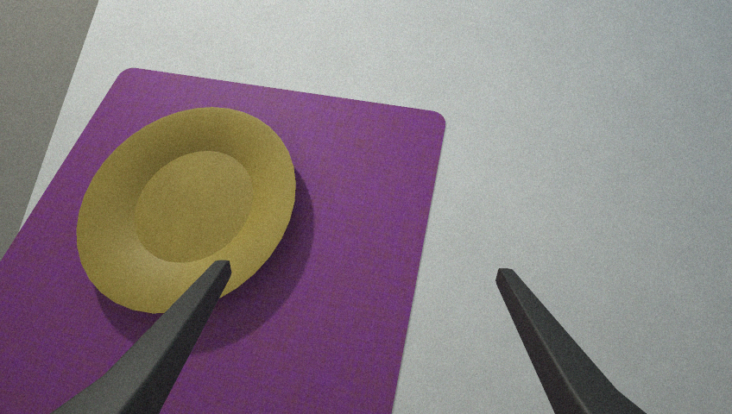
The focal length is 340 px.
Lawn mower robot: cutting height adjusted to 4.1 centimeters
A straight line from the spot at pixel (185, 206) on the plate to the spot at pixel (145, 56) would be 18.7 centimeters long.
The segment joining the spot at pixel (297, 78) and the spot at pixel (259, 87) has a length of 3.6 centimeters.
